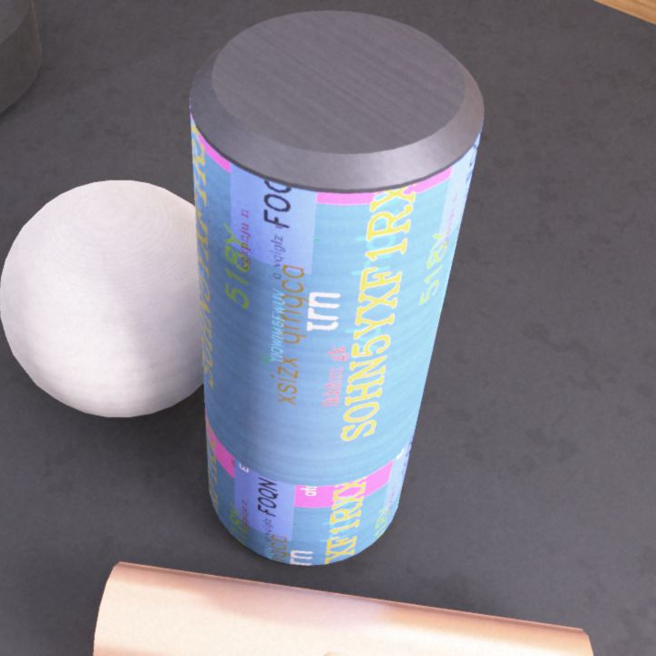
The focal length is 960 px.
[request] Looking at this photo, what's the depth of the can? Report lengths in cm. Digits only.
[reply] 16.9
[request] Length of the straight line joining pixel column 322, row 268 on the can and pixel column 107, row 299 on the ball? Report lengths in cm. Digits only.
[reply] 8.5
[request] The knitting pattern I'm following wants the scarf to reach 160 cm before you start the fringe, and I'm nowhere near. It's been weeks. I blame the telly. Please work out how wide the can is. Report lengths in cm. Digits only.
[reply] 5
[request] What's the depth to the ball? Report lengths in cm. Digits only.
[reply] 23.8
